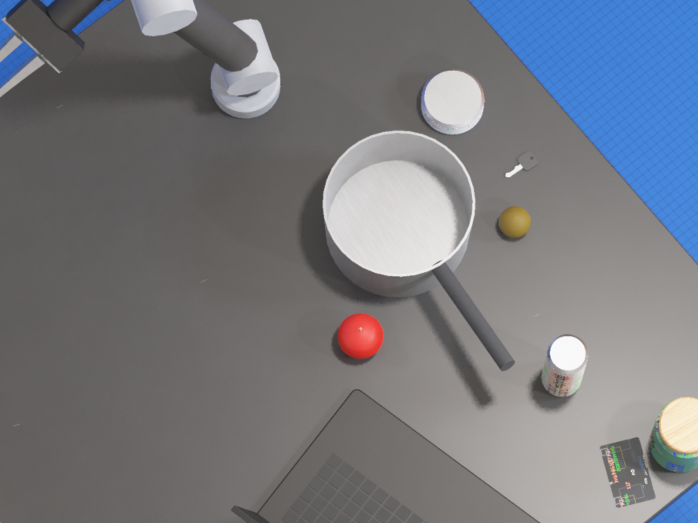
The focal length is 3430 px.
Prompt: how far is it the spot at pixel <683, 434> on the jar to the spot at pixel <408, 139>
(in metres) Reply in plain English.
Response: Approximately 0.54 metres.

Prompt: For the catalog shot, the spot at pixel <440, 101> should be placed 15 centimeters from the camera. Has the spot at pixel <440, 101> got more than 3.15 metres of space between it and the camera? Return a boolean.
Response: True

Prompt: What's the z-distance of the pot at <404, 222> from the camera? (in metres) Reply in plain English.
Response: Around 4.61 metres.

